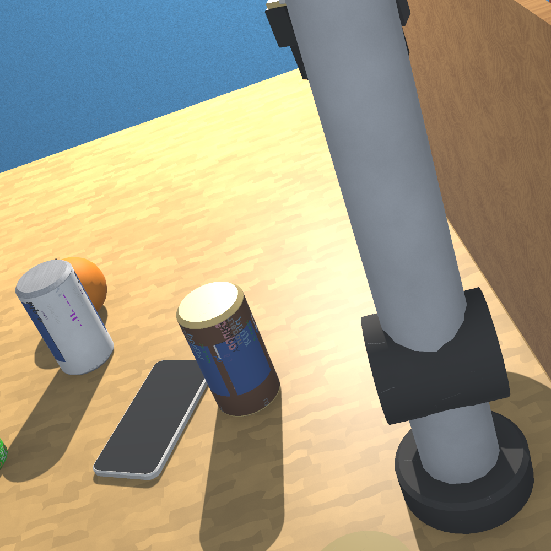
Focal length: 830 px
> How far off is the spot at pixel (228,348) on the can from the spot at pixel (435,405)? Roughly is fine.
0.24 metres.
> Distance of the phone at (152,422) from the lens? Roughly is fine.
0.82 metres.
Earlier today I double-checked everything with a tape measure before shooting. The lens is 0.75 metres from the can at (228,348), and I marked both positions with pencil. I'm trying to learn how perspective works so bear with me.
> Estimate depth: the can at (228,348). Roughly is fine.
0.75 metres.
